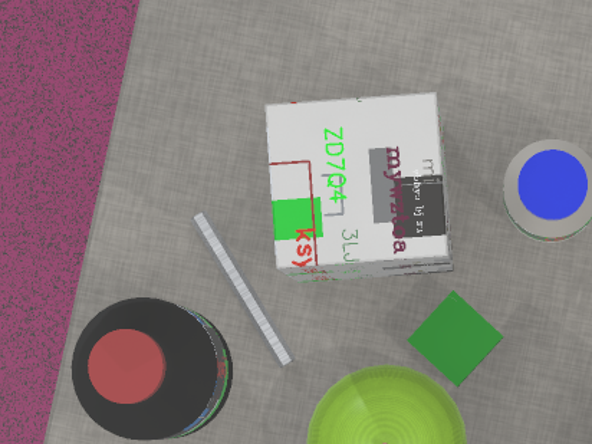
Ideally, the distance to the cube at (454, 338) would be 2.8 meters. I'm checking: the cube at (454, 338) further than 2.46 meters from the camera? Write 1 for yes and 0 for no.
0
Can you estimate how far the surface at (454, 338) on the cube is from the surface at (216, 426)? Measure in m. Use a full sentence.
A string stretched from the surface at (454, 338) on the cube to the surface at (216, 426) would measure 0.12 meters.
